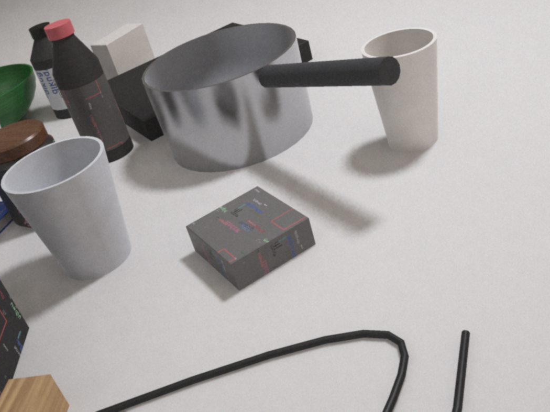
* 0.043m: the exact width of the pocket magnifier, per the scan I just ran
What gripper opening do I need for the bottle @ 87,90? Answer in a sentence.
I'd say 0.053m.
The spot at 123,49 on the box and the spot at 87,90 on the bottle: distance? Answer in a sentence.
I'd say 0.263m.
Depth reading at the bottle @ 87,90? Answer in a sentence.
It's 0.731m away.
